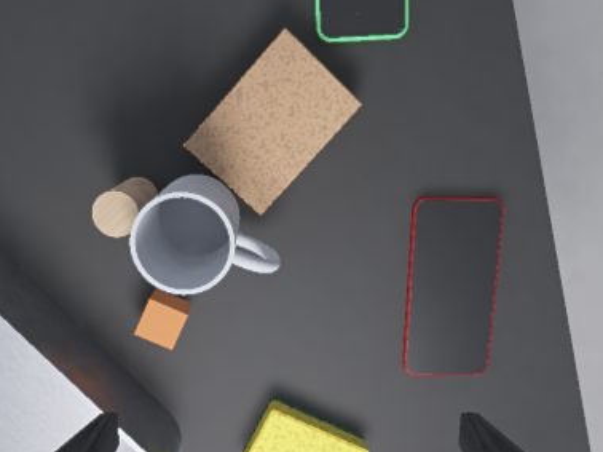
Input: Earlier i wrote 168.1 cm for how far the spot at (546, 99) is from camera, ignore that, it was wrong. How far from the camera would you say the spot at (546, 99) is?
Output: 125.4 cm
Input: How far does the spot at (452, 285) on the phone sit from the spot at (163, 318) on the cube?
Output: 24.7 cm
